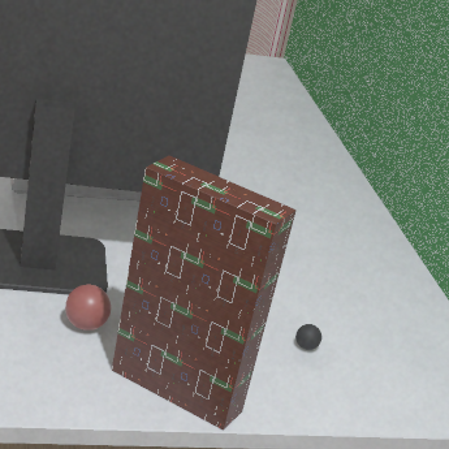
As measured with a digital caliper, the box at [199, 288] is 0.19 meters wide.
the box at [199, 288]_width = 0.19 meters
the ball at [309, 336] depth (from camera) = 1.46 meters
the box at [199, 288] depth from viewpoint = 1.22 meters
